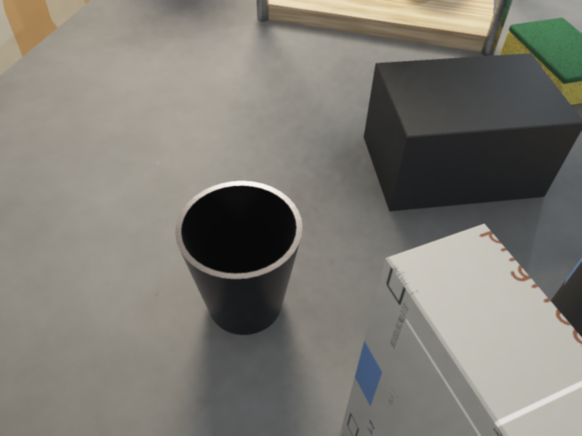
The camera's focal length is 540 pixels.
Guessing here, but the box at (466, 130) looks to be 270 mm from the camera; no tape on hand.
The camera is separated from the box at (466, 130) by 343 mm.
